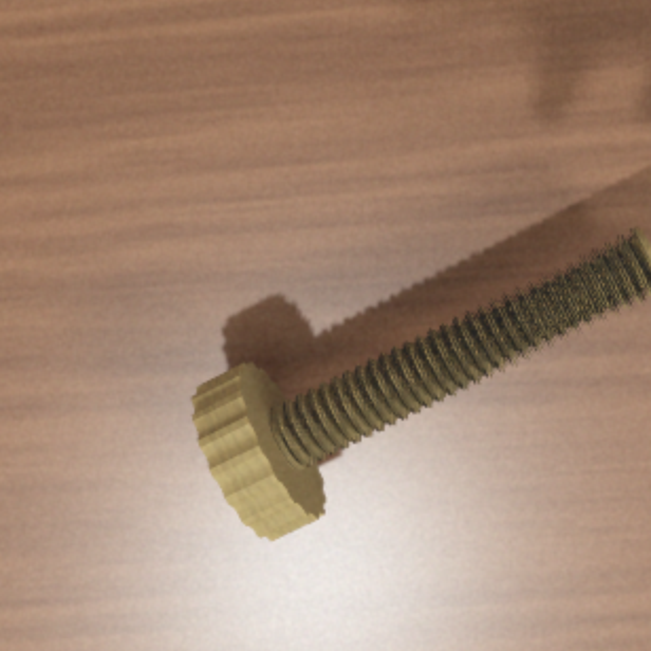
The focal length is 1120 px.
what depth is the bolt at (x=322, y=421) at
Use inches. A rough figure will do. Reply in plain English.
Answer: Relative to the camera, the bolt at (x=322, y=421) sits at a depth of 9 inches.
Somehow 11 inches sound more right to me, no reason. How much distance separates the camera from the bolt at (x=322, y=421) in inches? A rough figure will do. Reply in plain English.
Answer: In camera coordinates, the bolt at (x=322, y=421) has a depth of 9 inches.
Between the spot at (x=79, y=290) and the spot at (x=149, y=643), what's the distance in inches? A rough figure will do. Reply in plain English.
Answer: Taking depth into account, the spot at (x=79, y=290) and the spot at (x=149, y=643) are 4 inches apart.
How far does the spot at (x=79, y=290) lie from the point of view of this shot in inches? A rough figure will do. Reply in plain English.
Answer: Seen from the camera, the spot at (x=79, y=290) lies at a depth of 10 inches.
